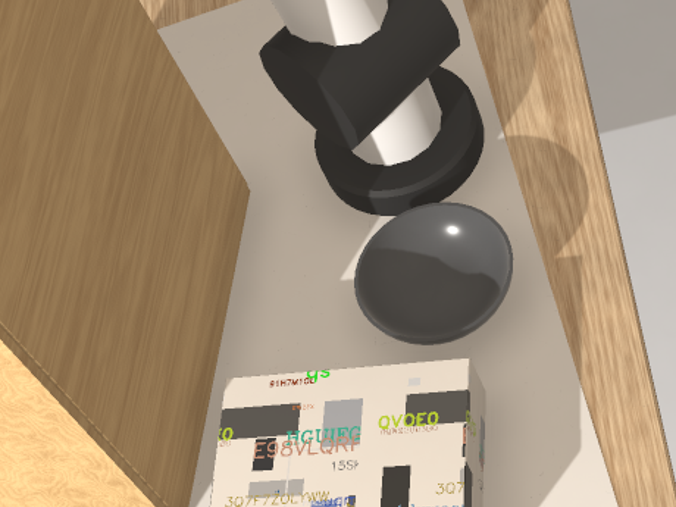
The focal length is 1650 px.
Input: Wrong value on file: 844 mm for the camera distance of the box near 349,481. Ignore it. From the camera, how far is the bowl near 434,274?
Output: Roughly 1314 mm.
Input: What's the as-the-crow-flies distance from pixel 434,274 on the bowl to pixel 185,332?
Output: Roughly 202 mm.
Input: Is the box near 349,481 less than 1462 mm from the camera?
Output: Yes.
